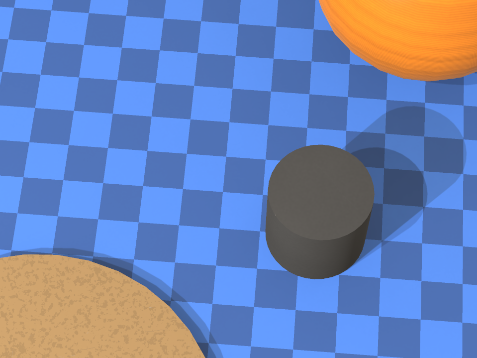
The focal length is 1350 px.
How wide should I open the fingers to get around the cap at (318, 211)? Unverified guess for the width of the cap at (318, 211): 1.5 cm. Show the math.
Depth: about 34.5 cm
Opposite edges: (267, 205), (369, 218)
Apparent size = sqrt((369 - 267)^2 + (218 - 205)^2) = 103 px
Real size = depth * apparent size / focal length = 34.5 * 103 / 1350 = 2.6 cm
